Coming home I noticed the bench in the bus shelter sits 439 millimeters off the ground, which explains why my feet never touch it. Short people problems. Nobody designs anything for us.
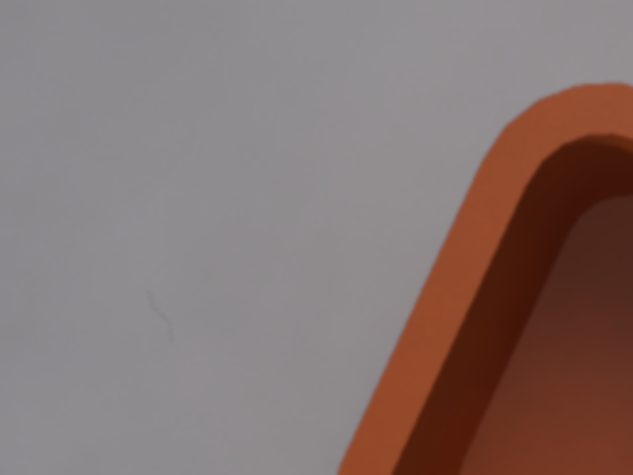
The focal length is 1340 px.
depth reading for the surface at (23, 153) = 307 millimeters
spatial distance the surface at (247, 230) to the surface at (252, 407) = 37 millimeters
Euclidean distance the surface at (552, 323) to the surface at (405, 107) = 56 millimeters
